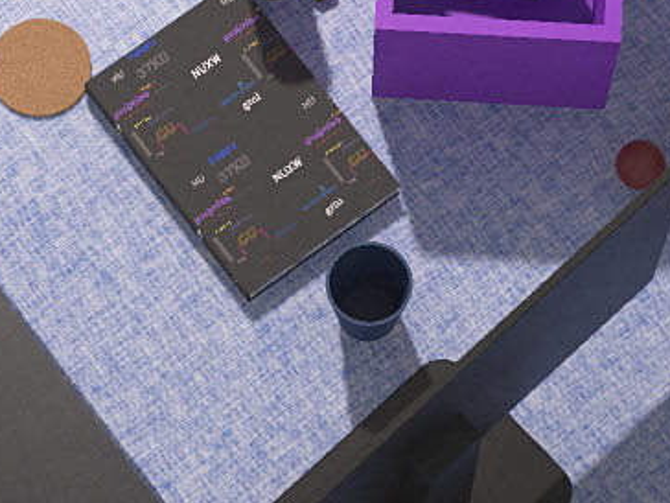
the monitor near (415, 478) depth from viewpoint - 2.67 meters.
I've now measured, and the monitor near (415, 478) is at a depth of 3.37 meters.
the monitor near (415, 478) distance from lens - 3.37 meters.
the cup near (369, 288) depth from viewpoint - 3.75 meters.
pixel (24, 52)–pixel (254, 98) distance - 0.26 meters.
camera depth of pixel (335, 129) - 3.77 meters.
